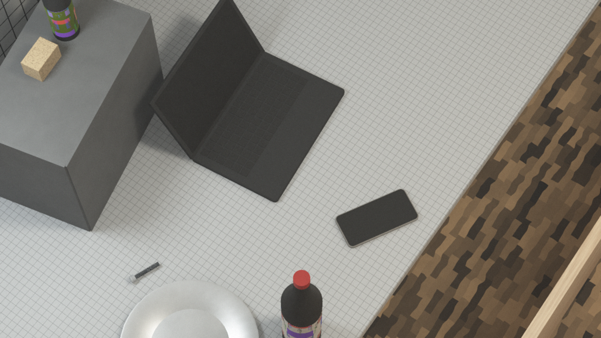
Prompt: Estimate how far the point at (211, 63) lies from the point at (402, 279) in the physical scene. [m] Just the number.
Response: 0.59

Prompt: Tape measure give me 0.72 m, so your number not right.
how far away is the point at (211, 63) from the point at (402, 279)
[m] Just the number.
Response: 0.72

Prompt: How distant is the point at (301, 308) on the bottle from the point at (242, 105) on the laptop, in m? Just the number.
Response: 0.7

